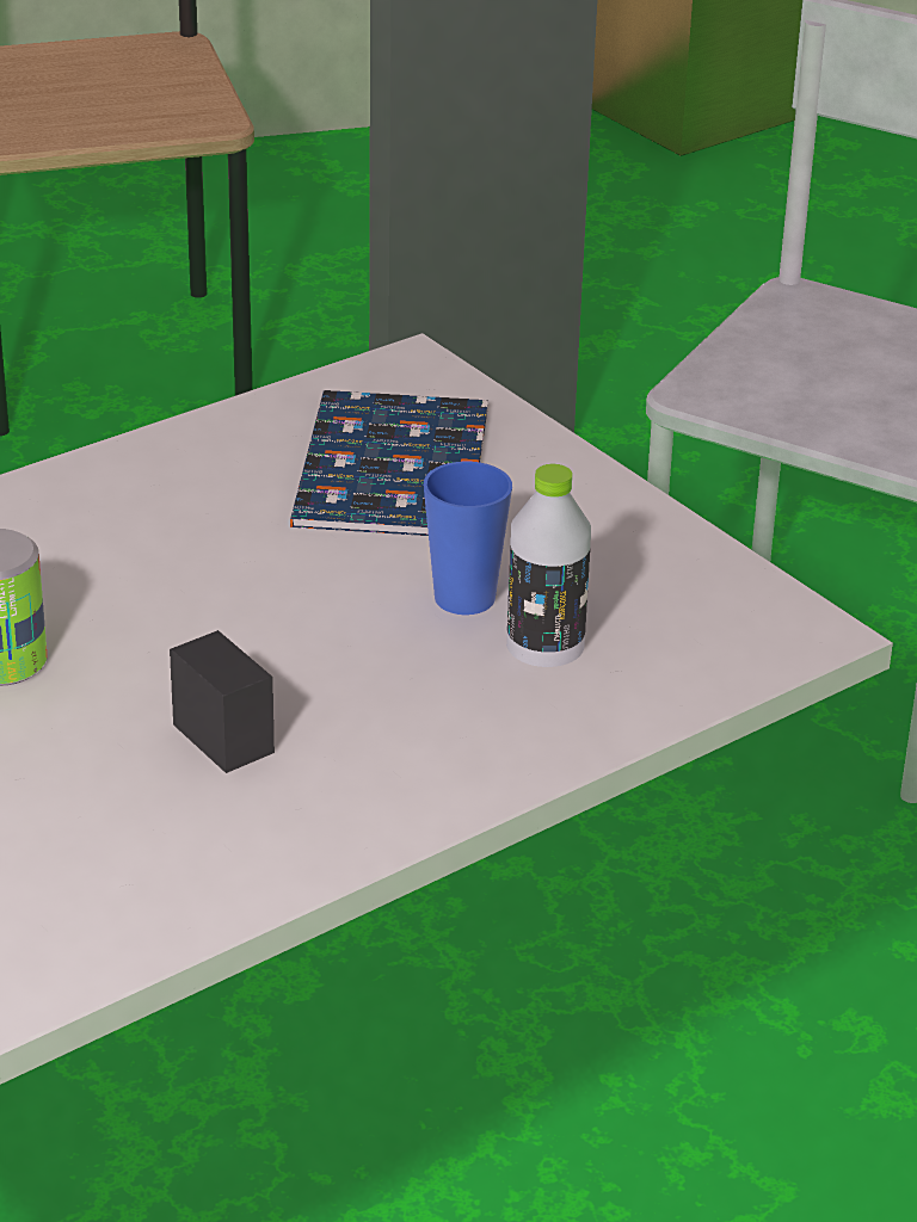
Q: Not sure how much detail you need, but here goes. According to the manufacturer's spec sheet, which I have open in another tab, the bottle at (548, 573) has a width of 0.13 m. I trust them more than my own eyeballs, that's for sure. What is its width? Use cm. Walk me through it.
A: True span ~ 13.0 cm (as stated)
No estimate is needed, so the answer is 13.0 cm.
